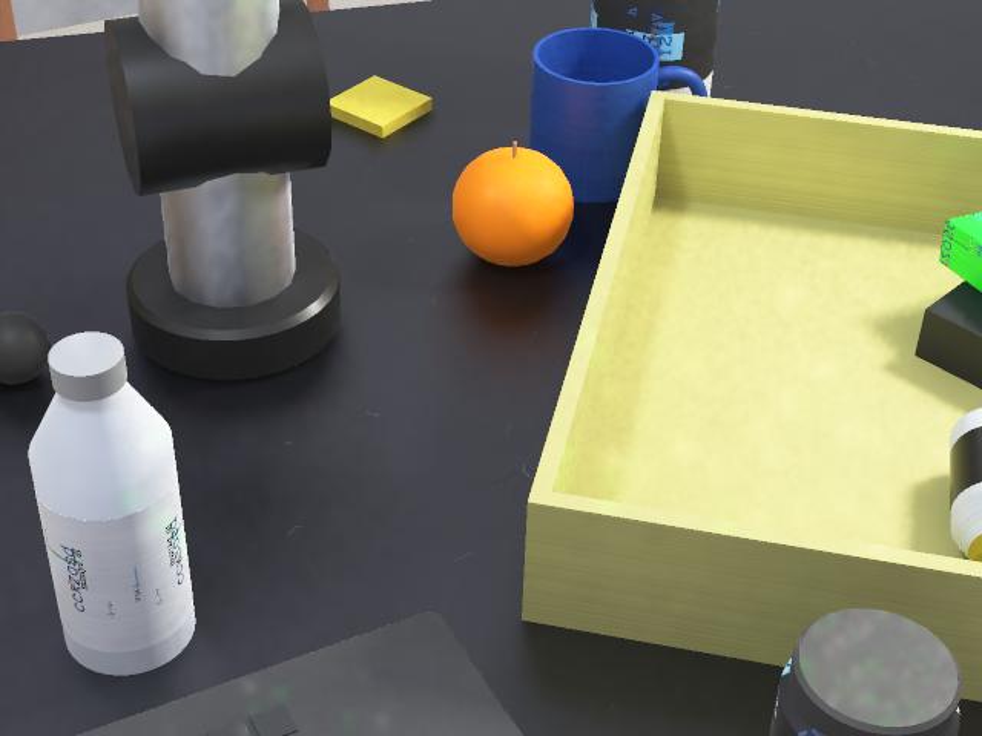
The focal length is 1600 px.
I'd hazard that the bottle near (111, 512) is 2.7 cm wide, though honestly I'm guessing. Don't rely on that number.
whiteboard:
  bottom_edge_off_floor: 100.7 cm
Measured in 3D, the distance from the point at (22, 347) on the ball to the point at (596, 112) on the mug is 38.3 cm.
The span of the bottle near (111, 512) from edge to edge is 5.8 cm.
